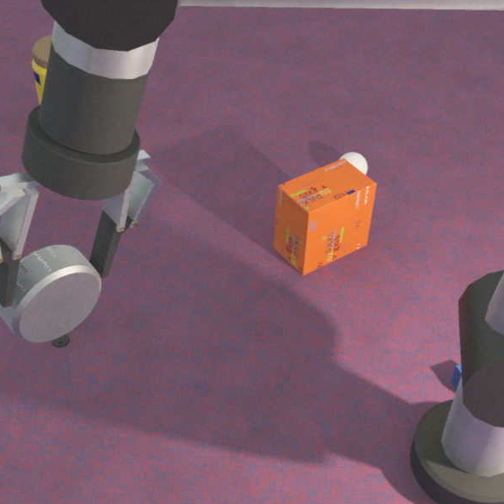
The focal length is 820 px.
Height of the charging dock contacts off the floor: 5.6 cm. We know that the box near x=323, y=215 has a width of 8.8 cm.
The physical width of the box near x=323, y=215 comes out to 8.8 cm.
